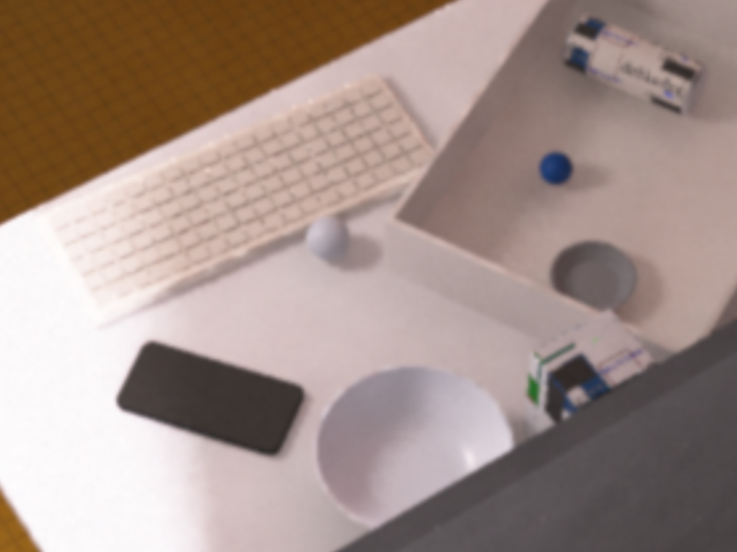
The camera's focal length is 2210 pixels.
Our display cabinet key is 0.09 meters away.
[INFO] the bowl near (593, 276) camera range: 1.99 meters
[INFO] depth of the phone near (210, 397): 1.92 meters
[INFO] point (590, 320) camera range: 1.81 meters
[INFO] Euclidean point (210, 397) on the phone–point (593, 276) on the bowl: 0.36 meters
